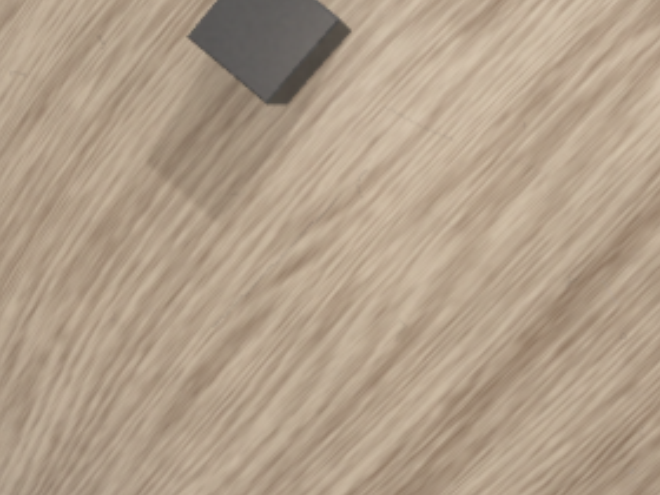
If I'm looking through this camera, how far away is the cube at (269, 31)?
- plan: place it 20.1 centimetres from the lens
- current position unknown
19.6 centimetres
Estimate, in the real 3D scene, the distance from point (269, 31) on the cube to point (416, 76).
5.3 centimetres
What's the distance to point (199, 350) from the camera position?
25.1 centimetres
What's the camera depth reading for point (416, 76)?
22.3 centimetres
